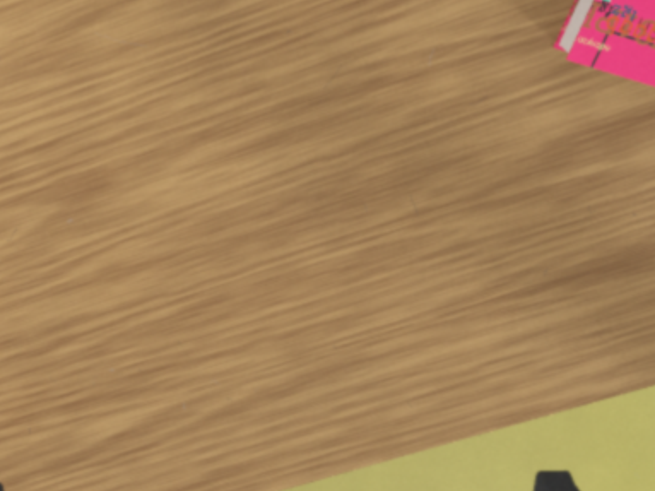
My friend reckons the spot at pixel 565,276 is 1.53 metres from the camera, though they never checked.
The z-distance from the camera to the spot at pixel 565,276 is 0.45 metres.
